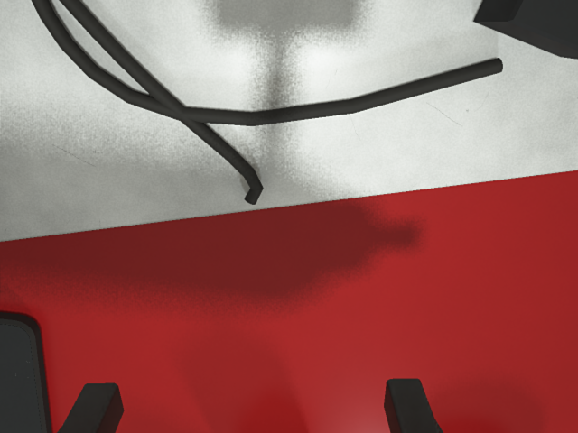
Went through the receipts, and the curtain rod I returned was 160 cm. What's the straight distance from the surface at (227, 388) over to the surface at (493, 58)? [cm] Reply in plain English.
From the surface at (227, 388) to the surface at (493, 58) it is 21.7 cm.

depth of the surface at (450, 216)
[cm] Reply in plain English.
The range from the camera to the surface at (450, 216) is 20.7 cm.

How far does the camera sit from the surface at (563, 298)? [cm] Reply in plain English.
The depth of the surface at (563, 298) is 22.7 cm.

